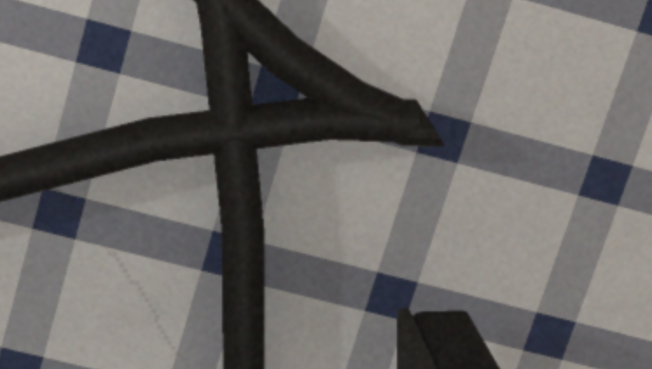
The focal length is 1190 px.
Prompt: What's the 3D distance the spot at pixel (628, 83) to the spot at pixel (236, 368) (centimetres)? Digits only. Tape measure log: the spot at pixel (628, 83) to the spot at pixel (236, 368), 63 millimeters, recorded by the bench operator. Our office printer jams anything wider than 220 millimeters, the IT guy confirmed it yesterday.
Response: 6.3

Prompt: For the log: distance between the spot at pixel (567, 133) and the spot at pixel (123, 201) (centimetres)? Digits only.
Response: 5.9

